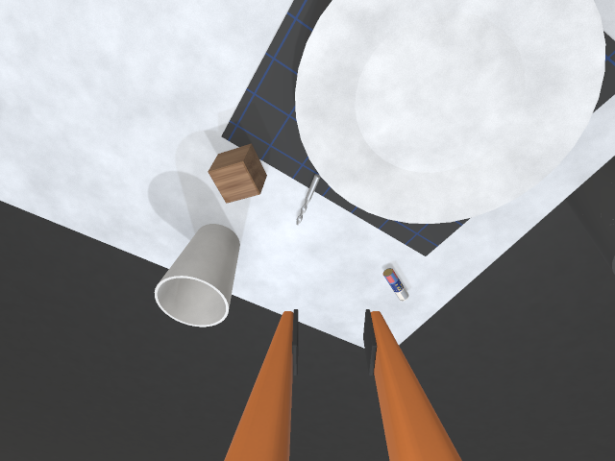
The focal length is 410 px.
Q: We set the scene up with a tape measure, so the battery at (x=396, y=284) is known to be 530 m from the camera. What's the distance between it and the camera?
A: 530 m can't be right. It looks like about 526 mm.
